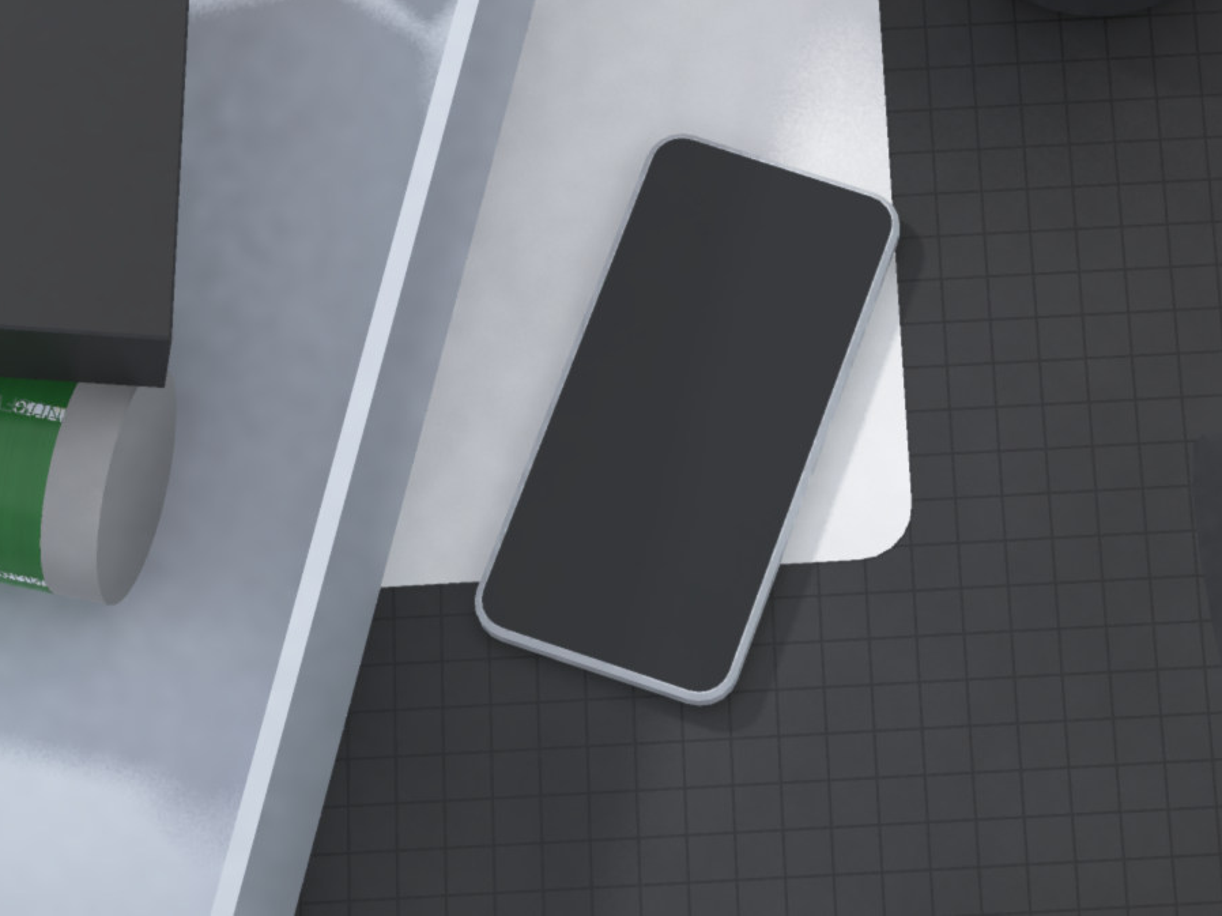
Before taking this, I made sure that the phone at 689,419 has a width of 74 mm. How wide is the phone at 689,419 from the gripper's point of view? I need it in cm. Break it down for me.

Physical size = 7.4 cm (as stated)
No estimate is needed, so the answer is 7.4 cm.
